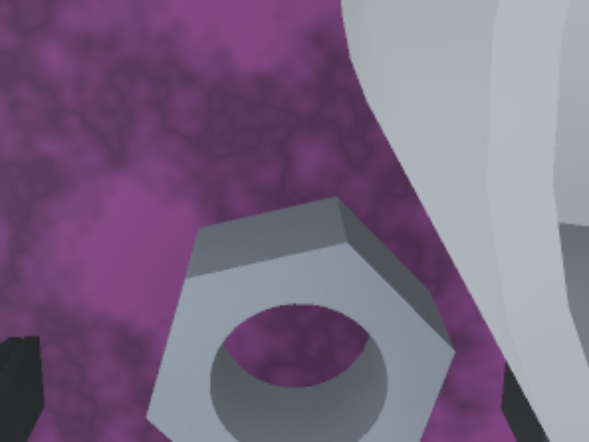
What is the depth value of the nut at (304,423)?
131 millimetres
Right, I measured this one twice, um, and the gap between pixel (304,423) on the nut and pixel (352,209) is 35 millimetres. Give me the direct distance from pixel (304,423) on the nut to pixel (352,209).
35 millimetres
